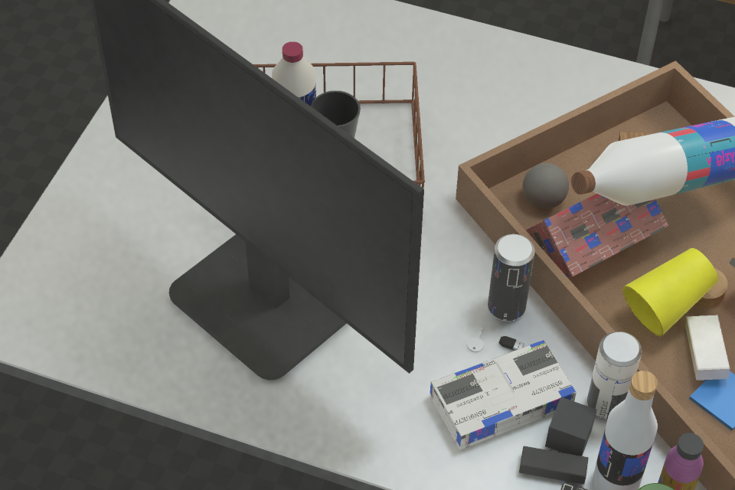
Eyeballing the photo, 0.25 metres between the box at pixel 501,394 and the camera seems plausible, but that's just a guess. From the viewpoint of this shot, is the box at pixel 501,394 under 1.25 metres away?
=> no
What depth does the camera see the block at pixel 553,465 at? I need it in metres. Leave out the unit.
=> 1.88
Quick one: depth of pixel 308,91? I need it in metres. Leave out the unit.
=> 2.17
